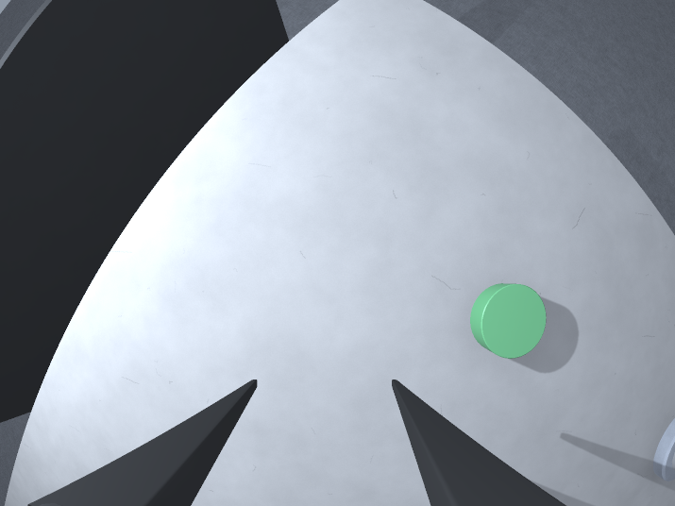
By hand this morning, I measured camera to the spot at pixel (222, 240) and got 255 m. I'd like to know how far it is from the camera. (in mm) 255 m can't be right. It looks like about 255 millimetres.
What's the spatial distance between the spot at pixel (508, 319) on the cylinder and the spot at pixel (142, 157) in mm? Close to 570 millimetres.
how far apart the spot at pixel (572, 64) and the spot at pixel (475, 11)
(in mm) It comes to 487 millimetres.
